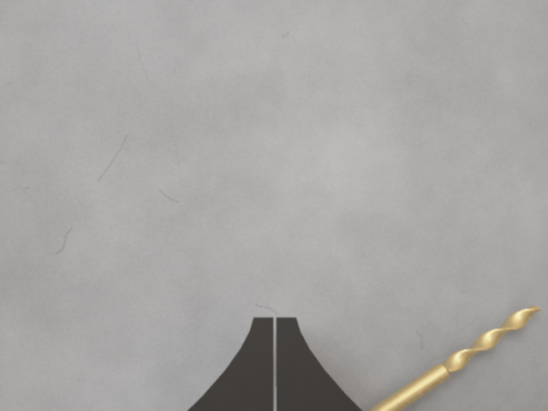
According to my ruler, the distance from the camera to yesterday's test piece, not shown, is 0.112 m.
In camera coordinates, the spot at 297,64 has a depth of 0.136 m.
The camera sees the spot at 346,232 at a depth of 0.132 m.
